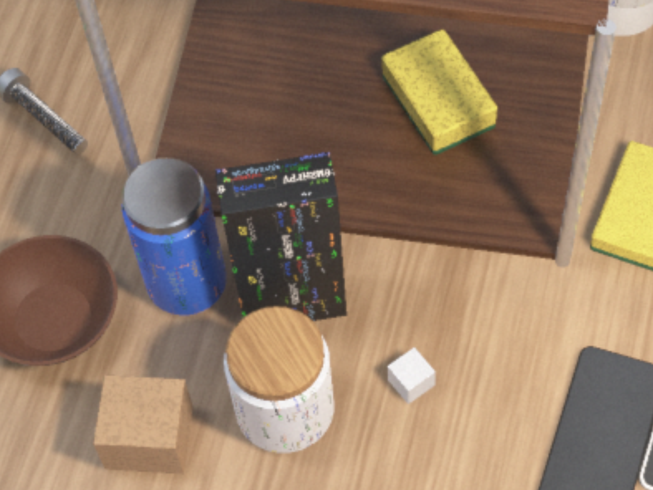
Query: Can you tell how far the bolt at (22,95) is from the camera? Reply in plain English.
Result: Close to 54.3 inches.
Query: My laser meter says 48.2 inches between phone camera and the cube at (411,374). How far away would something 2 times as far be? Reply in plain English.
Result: Going by the figure you gave, it's 96.4 inches.
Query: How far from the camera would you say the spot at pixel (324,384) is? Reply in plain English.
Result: The camera is 45.6 inches from the spot at pixel (324,384).
